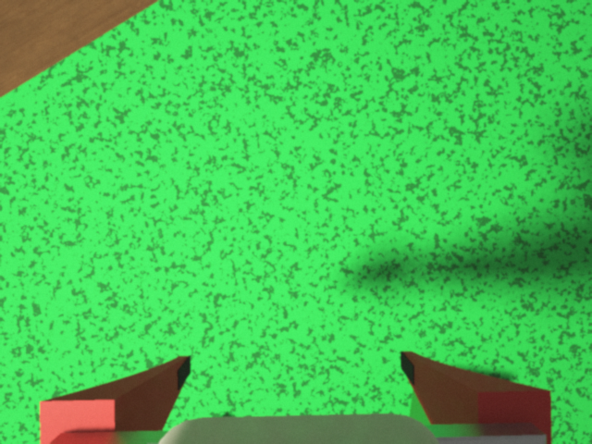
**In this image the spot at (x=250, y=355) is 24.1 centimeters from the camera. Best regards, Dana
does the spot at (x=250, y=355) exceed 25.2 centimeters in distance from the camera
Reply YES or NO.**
NO

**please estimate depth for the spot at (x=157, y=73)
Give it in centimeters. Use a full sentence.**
Relative to the camera, the spot at (x=157, y=73) sits at a depth of 23.4 centimeters.

